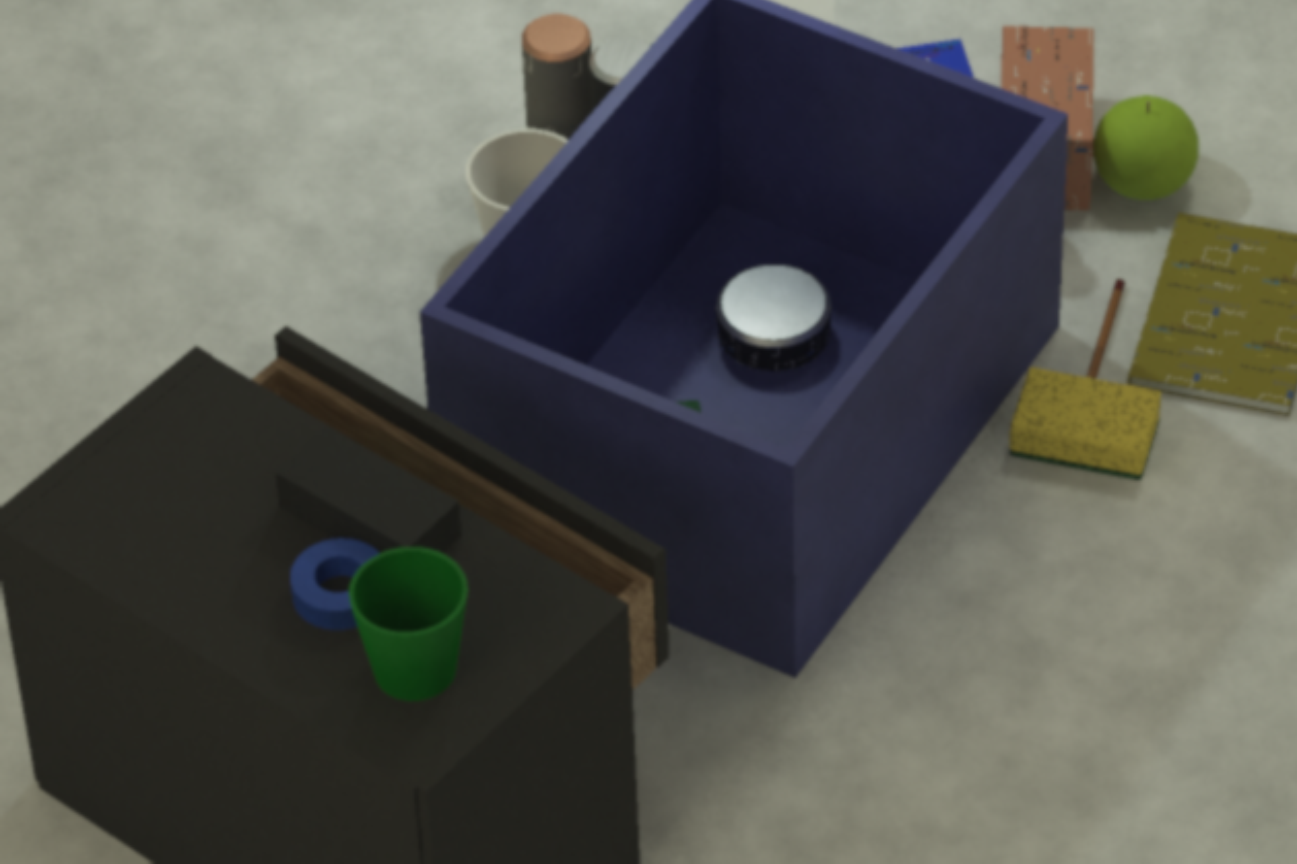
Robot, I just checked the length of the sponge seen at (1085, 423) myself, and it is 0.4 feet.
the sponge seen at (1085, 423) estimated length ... 0.4 feet
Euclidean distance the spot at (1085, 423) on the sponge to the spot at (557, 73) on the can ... 1.9 feet
